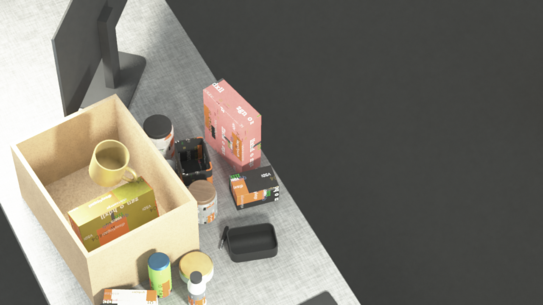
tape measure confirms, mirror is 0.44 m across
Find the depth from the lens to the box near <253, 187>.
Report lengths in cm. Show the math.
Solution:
Actual span: about 12.3 cm
Edges: (230, 193), (277, 181)
Span in pixels = sqrt((277 - 230)^2 + (193 - 181)^2) = 49 px
Focal length: about 1380 px
Depth = focal length * actual span / span in pixels = 1380 * 12.3 / 49 = 346.4 cm
